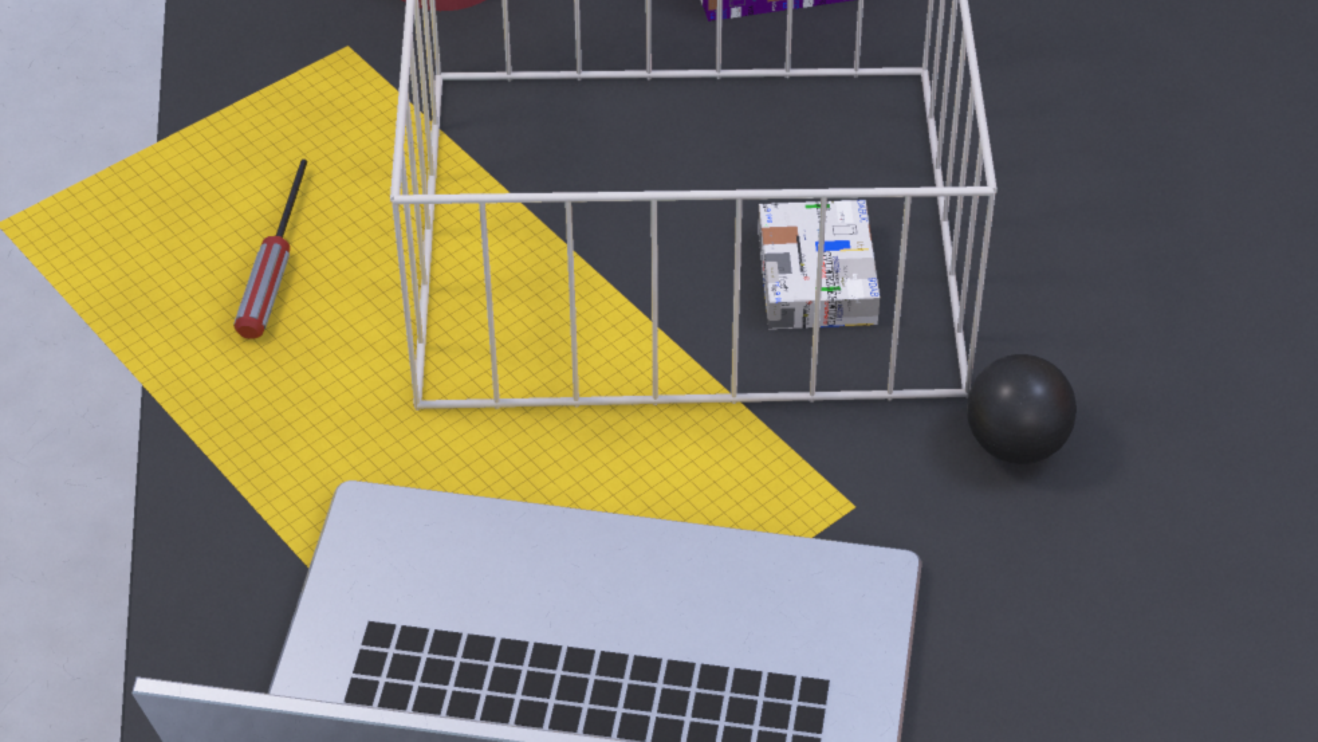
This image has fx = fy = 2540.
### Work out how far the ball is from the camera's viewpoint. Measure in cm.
151 cm.

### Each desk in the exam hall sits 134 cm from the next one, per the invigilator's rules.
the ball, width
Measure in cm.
7 cm.

